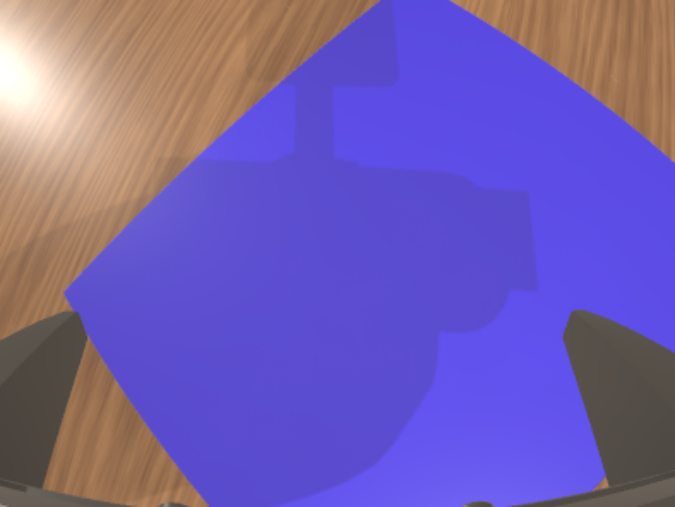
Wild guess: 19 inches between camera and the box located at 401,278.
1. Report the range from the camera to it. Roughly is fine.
7 inches
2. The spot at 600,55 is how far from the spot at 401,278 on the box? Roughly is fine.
6 inches
